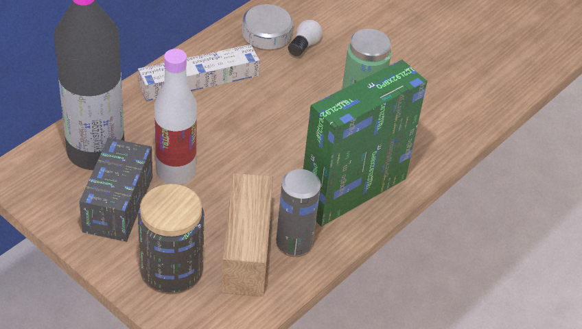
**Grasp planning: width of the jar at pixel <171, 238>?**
0.08 meters

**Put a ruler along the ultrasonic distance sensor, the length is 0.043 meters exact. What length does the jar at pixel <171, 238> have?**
0.15 meters or so.

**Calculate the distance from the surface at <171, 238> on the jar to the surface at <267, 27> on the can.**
The distance is about 0.55 meters.

